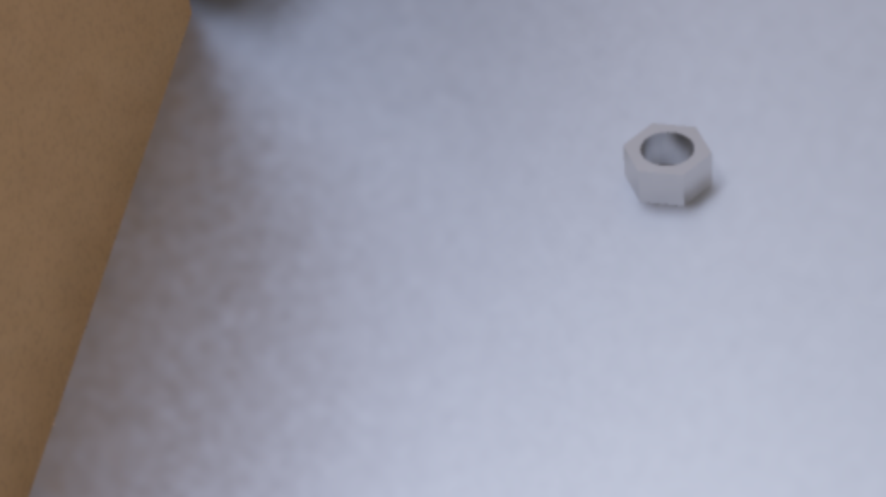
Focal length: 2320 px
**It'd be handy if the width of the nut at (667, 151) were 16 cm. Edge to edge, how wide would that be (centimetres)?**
1.4 cm

